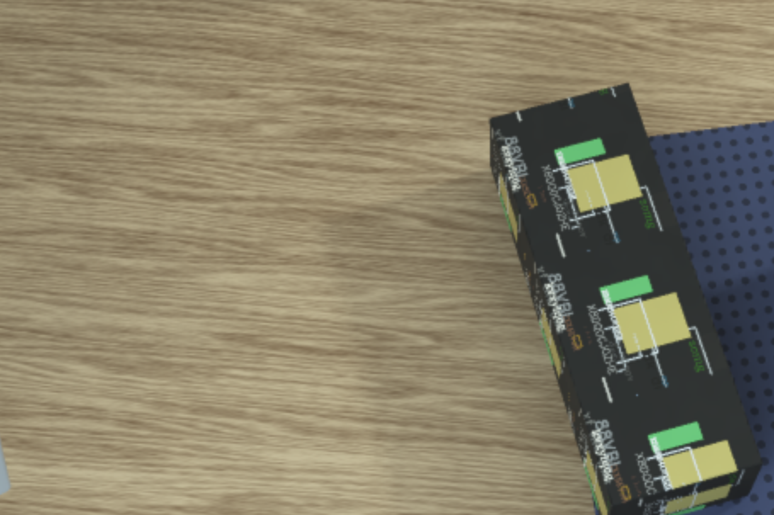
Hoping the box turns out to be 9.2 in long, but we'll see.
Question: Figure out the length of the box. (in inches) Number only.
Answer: 8.7

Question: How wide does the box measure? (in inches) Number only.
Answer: 3.3

